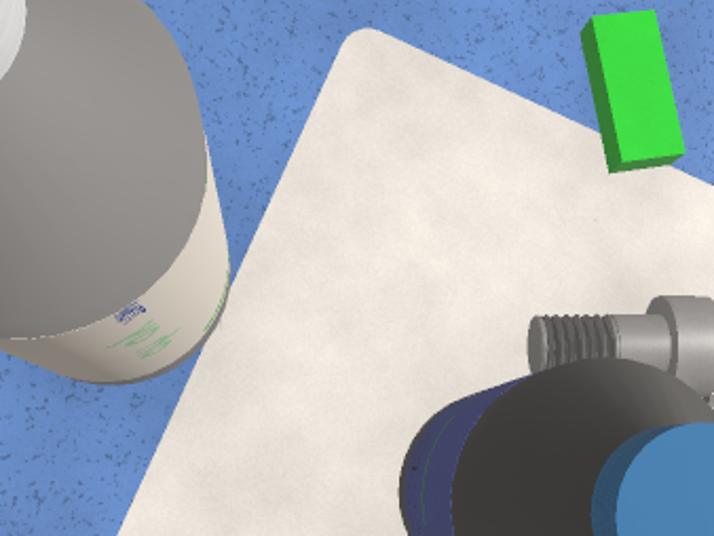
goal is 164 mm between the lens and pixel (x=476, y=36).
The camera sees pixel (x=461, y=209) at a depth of 325 mm.
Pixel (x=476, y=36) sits 336 mm from the camera.
